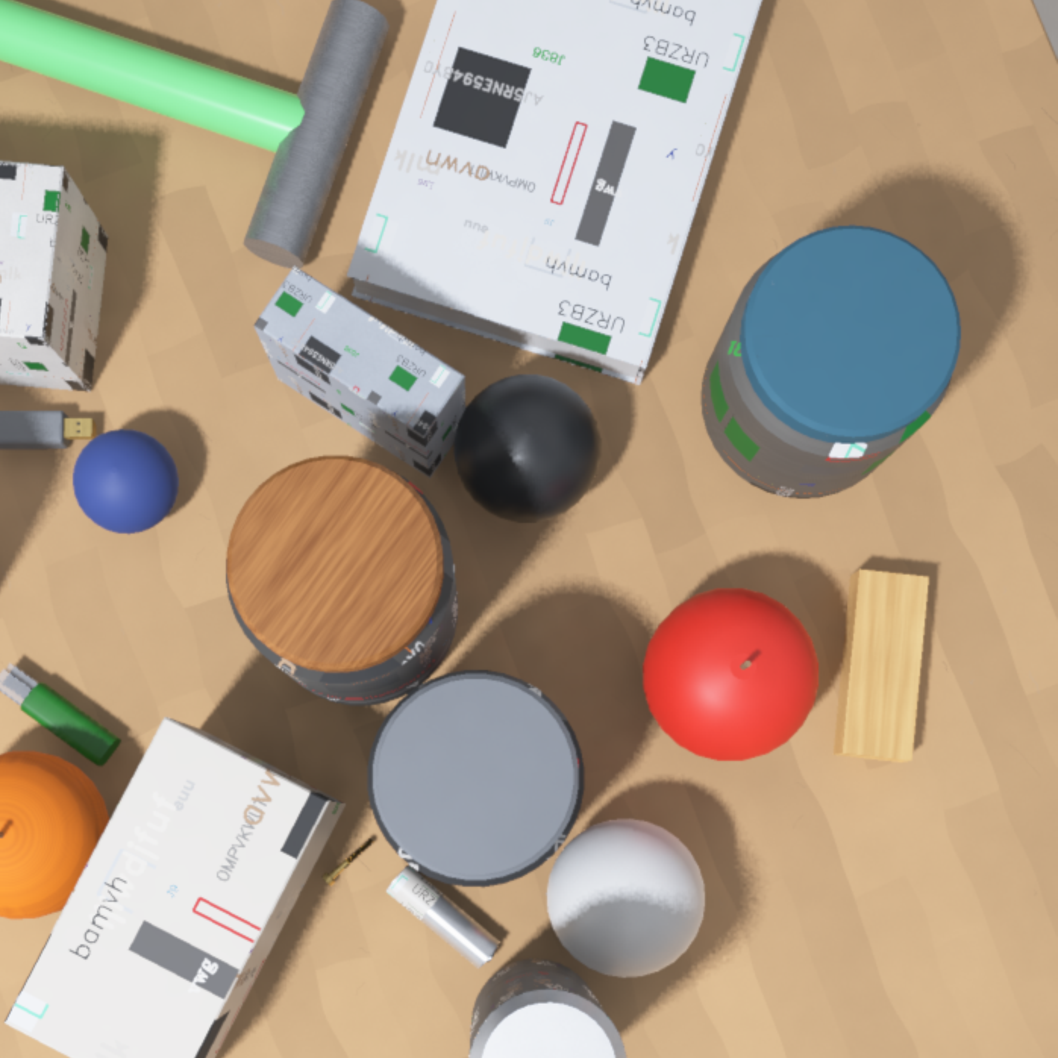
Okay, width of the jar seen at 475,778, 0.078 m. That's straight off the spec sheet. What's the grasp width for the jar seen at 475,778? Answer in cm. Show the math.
True span = 7.8 cm (from the question)
Answer: 7.8 cm
